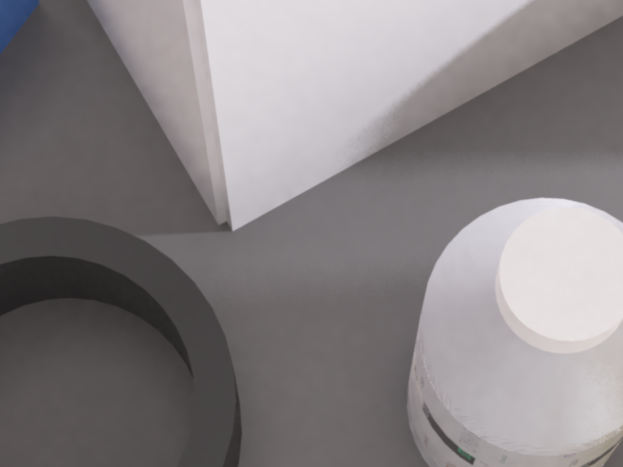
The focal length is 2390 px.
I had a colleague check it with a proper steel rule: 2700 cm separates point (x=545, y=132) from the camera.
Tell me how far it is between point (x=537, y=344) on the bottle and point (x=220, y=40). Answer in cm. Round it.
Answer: 10 cm
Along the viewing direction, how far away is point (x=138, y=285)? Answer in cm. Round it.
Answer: 62 cm
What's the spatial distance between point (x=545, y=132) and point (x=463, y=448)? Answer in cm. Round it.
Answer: 12 cm
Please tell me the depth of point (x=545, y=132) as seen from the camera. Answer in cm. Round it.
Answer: 2700 cm can't be right. It looks like about 68 cm.
